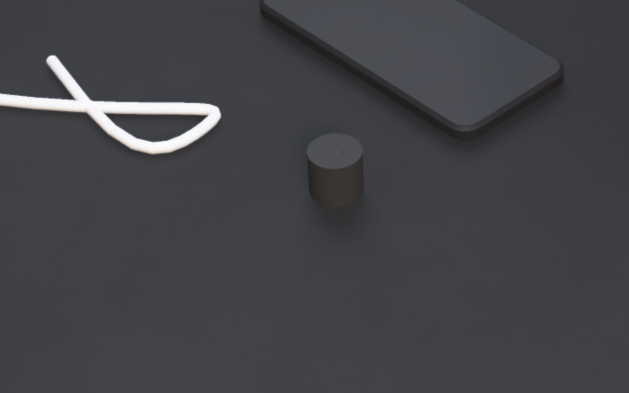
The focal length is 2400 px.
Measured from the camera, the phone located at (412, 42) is 111 cm away.
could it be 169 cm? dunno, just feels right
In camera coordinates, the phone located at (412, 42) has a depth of 111 cm.
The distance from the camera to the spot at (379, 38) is 112 cm.
